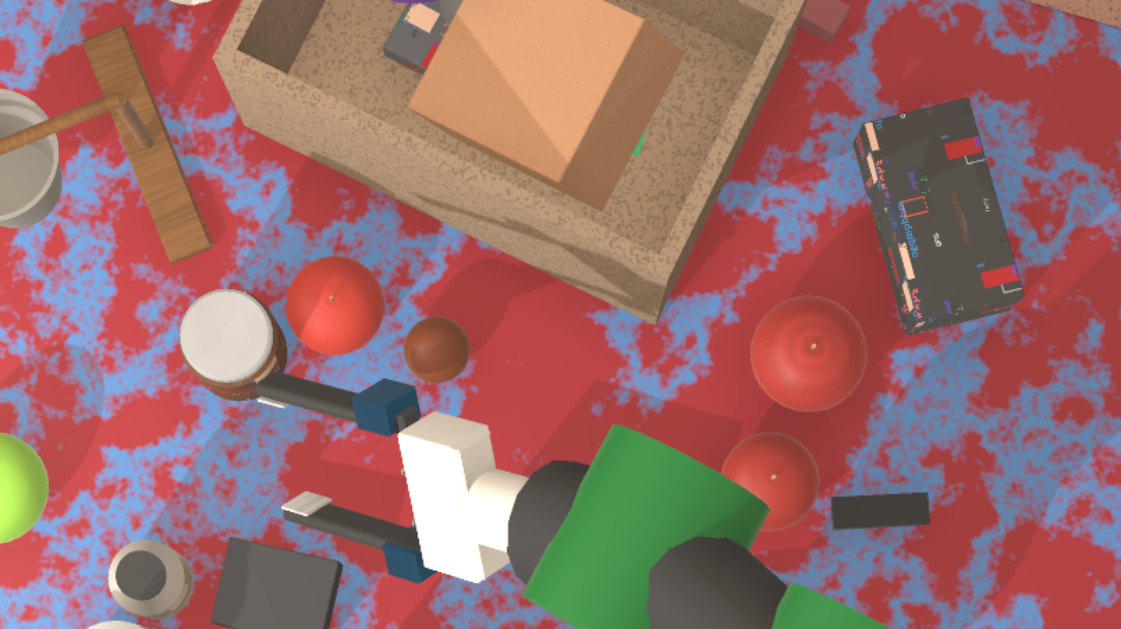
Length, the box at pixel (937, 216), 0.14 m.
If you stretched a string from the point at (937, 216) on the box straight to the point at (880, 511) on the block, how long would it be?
It comes to 0.2 m.
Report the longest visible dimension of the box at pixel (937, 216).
It's 0.14 m long.
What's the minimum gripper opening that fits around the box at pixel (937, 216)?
0.08 m wide.
